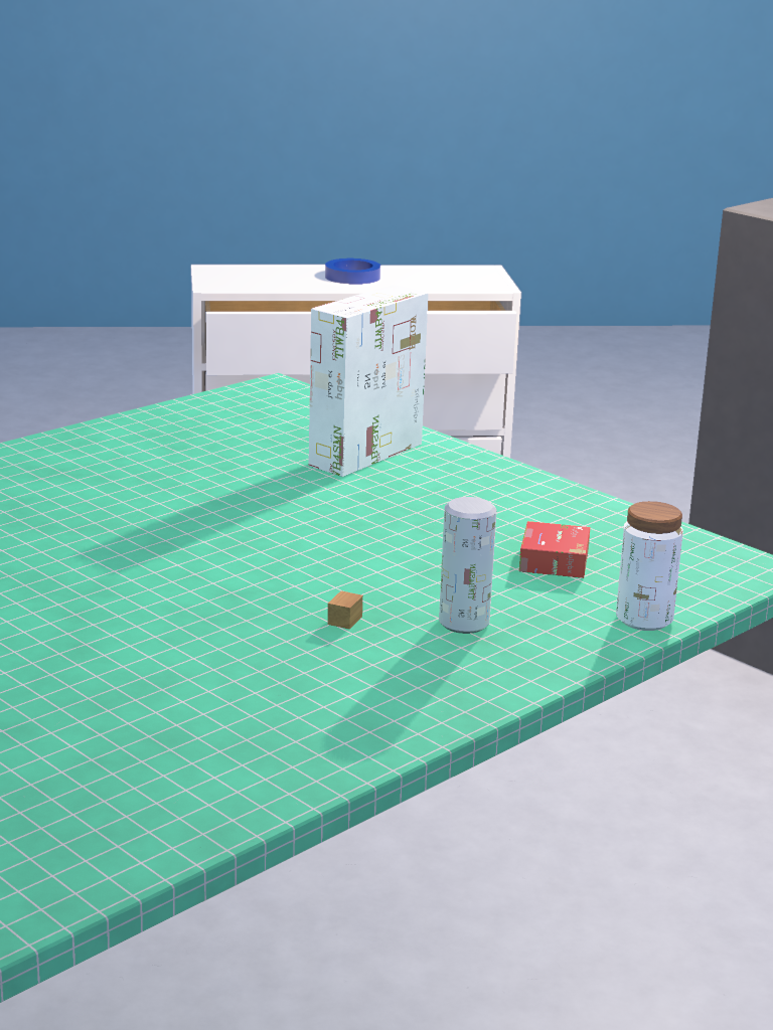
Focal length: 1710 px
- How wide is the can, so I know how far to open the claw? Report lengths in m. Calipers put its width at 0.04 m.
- The stated value is 0.04 m.
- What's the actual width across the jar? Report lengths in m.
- 0.05 m wide.
